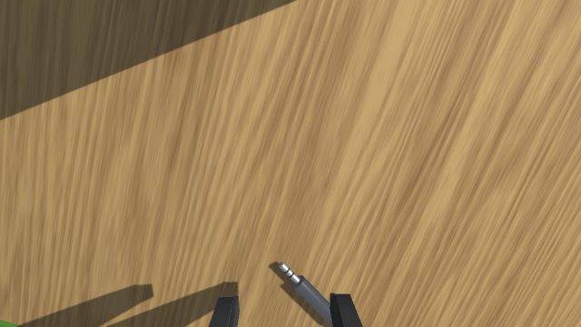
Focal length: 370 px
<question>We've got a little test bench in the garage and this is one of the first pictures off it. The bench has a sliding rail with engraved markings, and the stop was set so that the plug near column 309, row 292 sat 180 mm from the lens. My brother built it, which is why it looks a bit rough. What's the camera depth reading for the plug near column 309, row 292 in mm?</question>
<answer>180 mm.</answer>
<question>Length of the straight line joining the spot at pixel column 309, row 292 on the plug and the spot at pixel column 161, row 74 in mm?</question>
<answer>120 mm.</answer>
